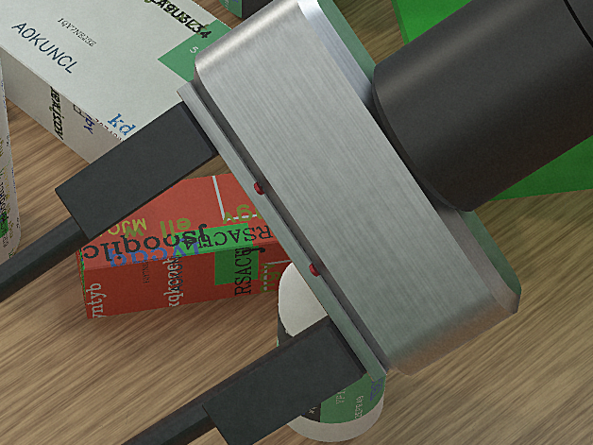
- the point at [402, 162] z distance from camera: 0.675m
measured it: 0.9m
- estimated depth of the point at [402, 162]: 0.9m
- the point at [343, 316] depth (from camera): 0.929m
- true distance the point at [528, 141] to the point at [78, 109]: 0.54m
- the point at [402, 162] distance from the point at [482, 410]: 0.393m
